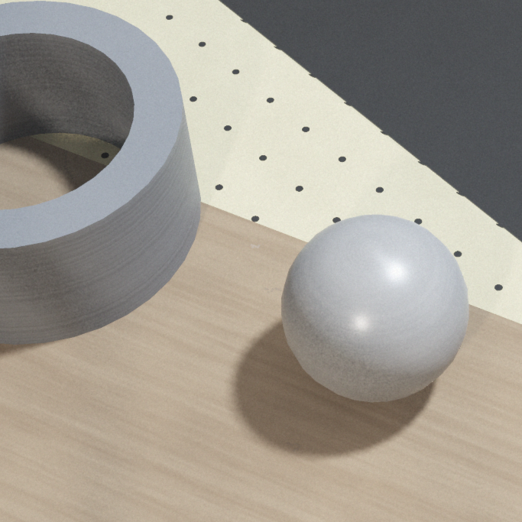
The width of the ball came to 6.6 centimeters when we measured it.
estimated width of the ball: 6.6 centimeters
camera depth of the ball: 63.3 centimeters
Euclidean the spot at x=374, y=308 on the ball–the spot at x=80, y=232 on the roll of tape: 11.4 centimeters
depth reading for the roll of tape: 66.1 centimeters
